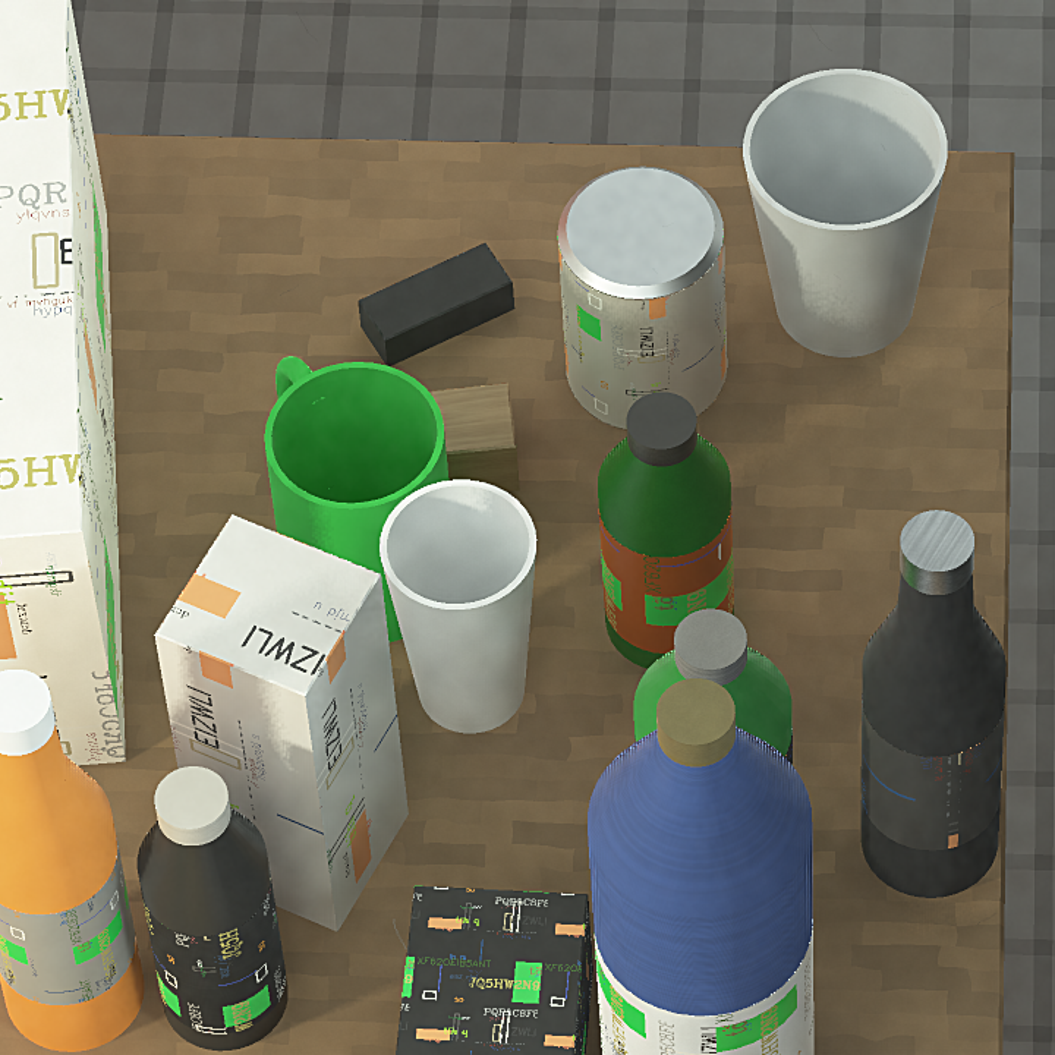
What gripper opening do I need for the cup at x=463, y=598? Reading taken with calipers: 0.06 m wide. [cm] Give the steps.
Actual size ≈ 6.0 cm (from the question)
No estimate is needed, so the answer is 6.0 cm.
